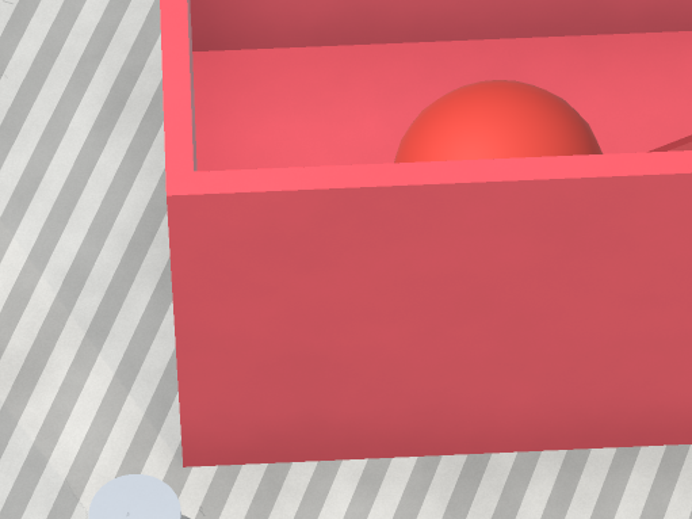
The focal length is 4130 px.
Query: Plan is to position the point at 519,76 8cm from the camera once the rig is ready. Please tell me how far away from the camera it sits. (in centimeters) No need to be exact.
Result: It's roughly 162cm from the lens.
